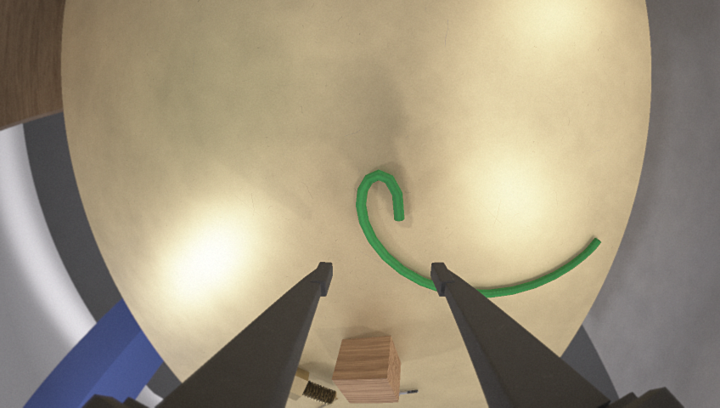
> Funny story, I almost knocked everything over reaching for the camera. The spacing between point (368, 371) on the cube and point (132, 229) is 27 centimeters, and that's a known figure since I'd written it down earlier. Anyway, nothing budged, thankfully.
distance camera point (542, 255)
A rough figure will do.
16 centimeters.
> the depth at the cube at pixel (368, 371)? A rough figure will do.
18 centimeters.
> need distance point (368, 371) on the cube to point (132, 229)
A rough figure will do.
27 centimeters.
